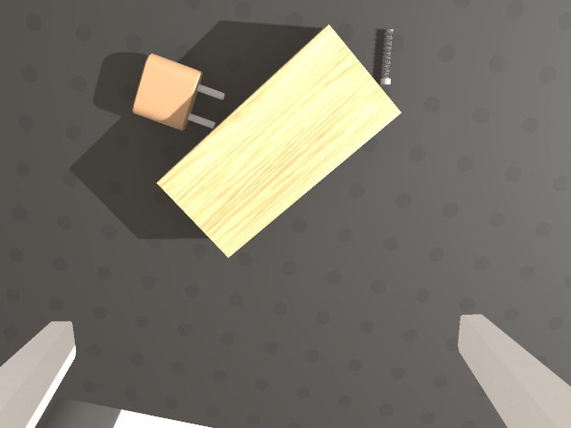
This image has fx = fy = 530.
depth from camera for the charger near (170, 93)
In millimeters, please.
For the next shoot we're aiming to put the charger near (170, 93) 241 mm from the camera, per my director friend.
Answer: around 321 mm
